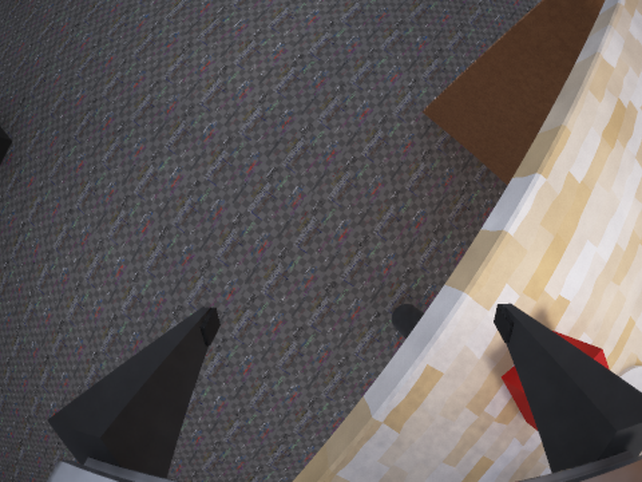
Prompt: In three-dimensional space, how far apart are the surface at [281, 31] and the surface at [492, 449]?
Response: That's roughly 46.9 inches.

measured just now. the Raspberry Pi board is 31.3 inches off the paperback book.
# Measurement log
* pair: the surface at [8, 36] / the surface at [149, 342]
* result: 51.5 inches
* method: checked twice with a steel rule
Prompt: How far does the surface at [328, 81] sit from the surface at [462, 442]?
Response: Straight line: 38.4 inches.

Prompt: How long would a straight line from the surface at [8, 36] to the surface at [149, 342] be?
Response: That's given as 51.5 inches.

